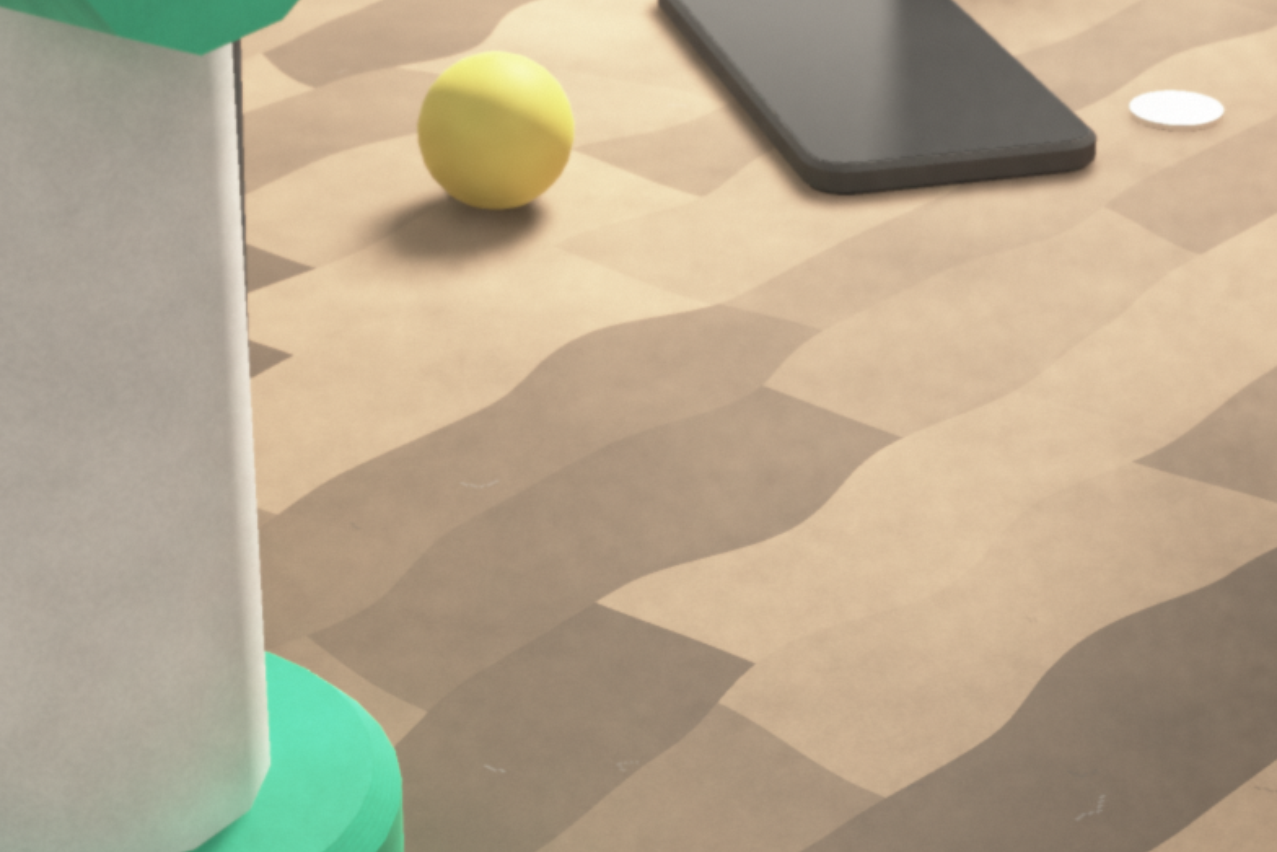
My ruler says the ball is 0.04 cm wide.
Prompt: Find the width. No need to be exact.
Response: It looks closer to 0.04 metres, so I'd double-check that 0.04 cm.

